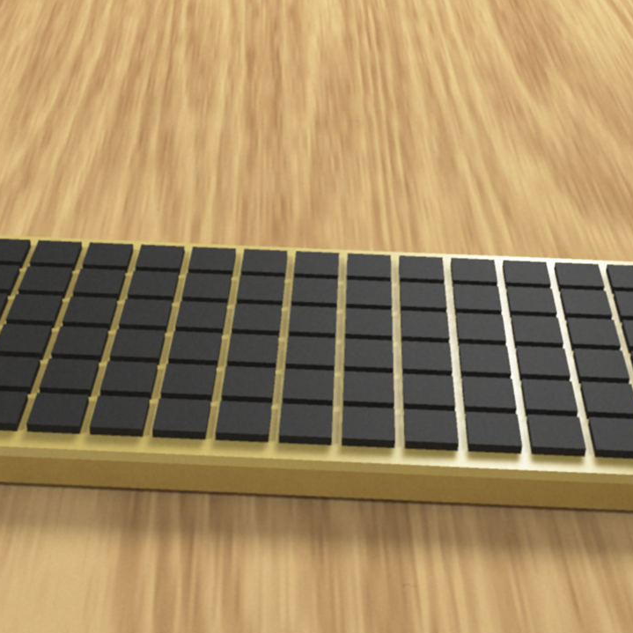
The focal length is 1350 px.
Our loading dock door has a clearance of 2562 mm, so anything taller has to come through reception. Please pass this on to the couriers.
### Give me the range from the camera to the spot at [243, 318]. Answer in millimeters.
458 mm

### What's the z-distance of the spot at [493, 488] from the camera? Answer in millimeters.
400 mm

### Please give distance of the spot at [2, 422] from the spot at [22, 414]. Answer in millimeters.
9 mm

